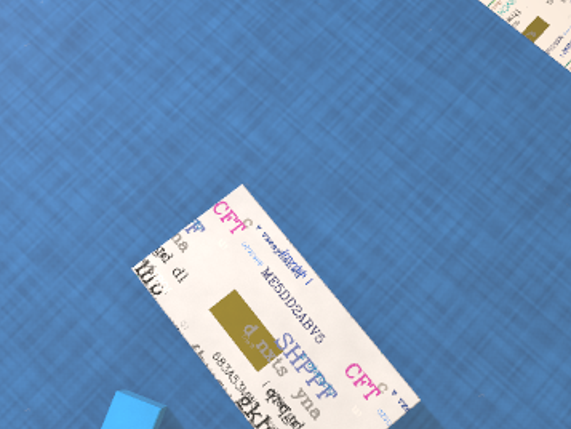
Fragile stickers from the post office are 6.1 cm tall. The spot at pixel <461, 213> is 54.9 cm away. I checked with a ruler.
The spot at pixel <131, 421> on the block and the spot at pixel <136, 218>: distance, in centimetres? 17.9
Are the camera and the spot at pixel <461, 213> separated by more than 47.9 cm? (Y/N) Y
